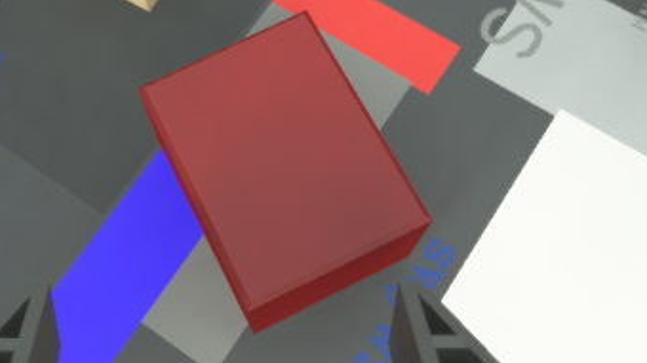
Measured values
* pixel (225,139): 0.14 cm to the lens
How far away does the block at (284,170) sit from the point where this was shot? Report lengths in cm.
18.5 cm
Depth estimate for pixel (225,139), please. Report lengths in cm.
Roughly 18.7 cm. The 0.14 cm figure must have the wrong number or unit.
